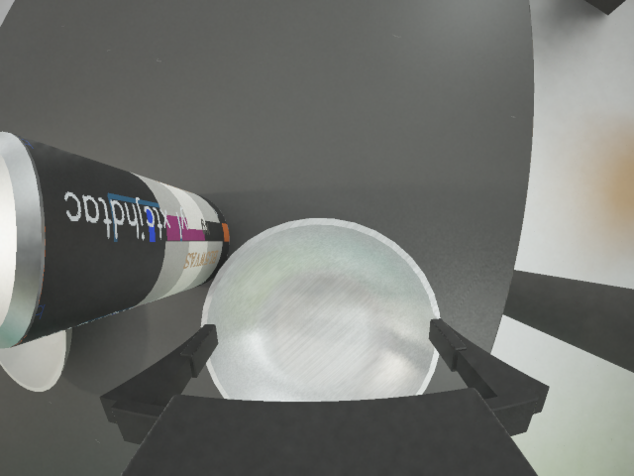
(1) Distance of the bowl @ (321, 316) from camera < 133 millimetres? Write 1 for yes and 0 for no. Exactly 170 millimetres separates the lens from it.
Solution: 0
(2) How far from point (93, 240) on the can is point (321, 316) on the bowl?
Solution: about 126 millimetres
